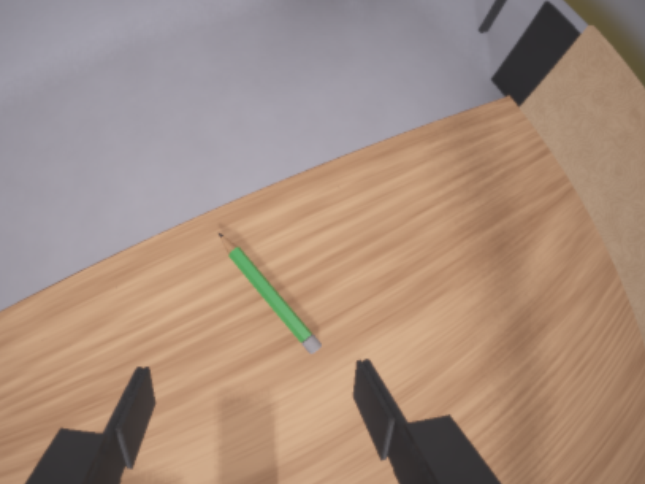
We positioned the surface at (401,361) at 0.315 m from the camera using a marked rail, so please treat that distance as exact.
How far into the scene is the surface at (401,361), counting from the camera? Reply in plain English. The depth at the surface at (401,361) is 0.315 m.
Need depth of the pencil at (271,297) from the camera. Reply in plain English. Relative to the camera, the pencil at (271,297) sits at a depth of 0.298 m.
